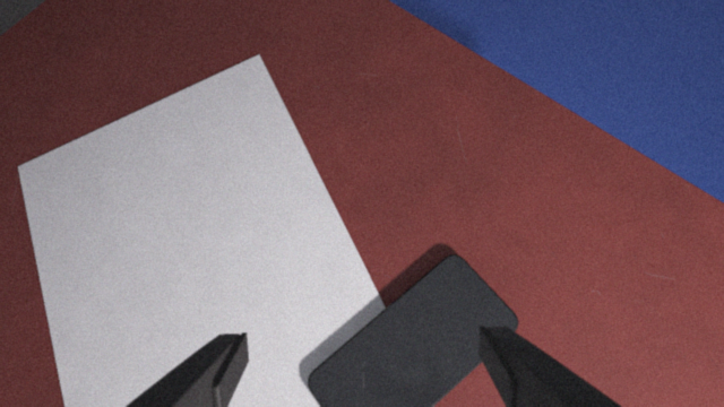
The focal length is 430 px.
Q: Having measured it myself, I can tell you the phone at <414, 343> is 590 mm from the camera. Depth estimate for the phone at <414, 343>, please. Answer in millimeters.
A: 590 mm
